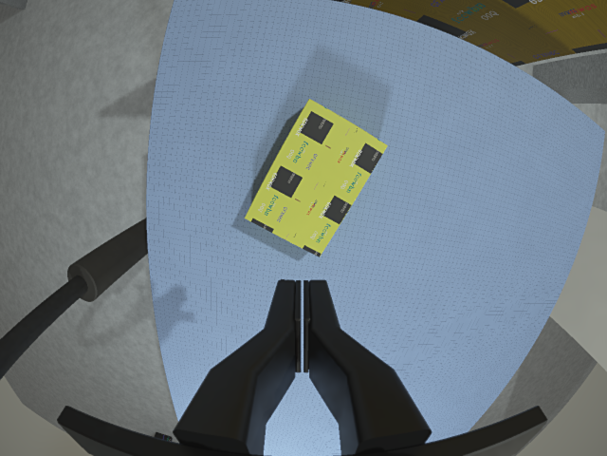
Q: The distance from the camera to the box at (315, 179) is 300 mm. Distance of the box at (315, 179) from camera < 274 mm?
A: no
